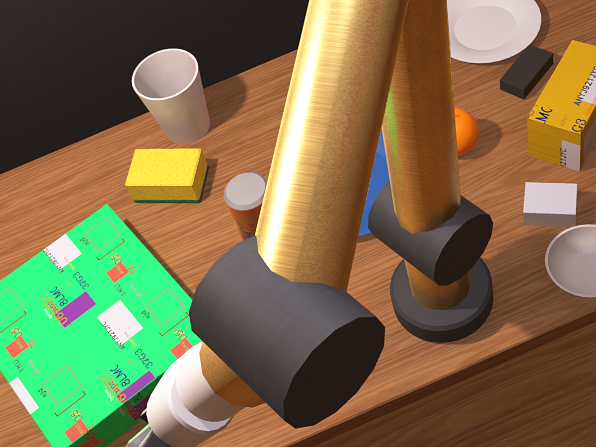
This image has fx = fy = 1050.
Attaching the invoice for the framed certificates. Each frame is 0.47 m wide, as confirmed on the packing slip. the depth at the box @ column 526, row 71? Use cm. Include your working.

True size ≈ 7.4 cm
Opposite edges: (509, 93), (544, 50)
Size in pixels = √((544 - 509)² + (93 - 50)²) = 55 px
Depth = focal length · true size / size in pixels = 1050 · 7.4 / 55 = 141.3 cm
